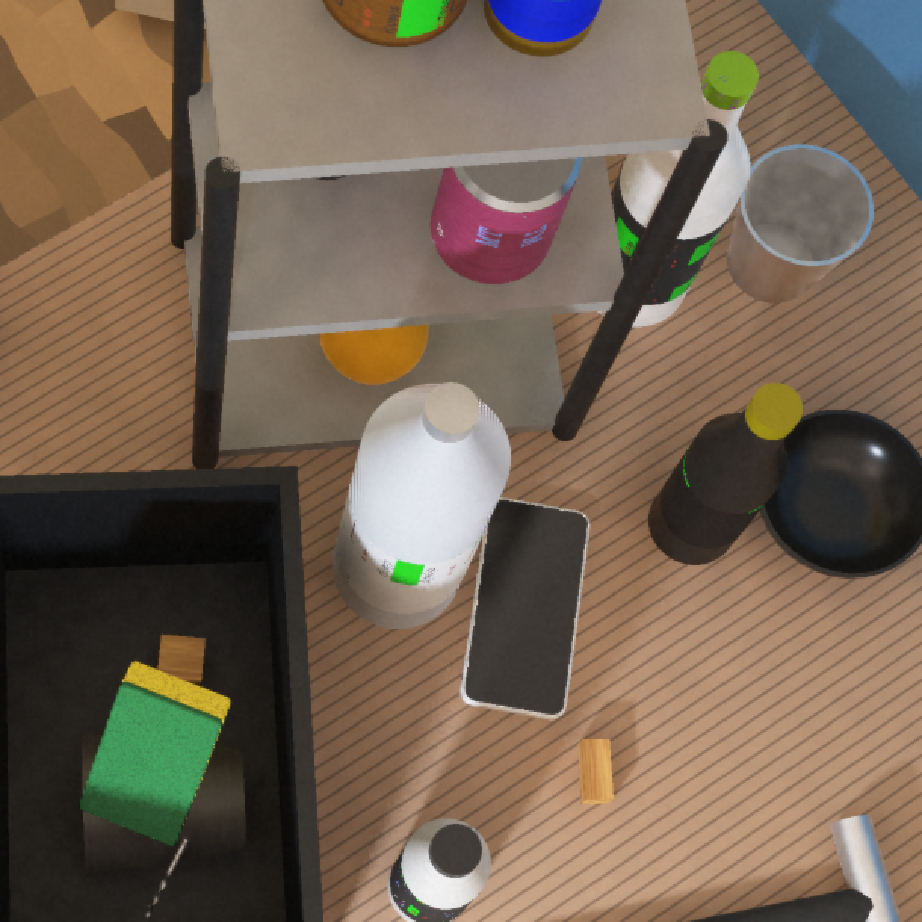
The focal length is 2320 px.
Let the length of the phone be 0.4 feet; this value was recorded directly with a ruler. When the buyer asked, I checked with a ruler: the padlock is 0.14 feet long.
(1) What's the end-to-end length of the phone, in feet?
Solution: 0.4 feet
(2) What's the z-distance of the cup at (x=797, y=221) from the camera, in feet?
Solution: ~4.5 feet
